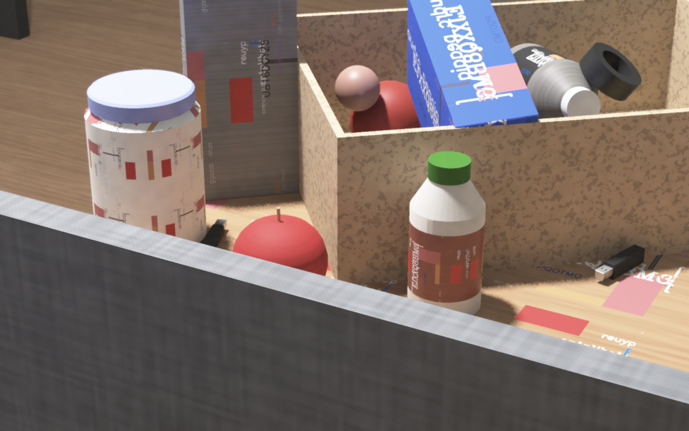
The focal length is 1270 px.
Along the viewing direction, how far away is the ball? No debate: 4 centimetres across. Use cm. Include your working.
True size = 4.0 cm, as given
Endpoints: (335, 88), (379, 88)
Size in the image = 379 - 335 = 44 px
Distance = focal length * true size / size in the image = 1270 * 4.0 / 44 = 115.5 cm
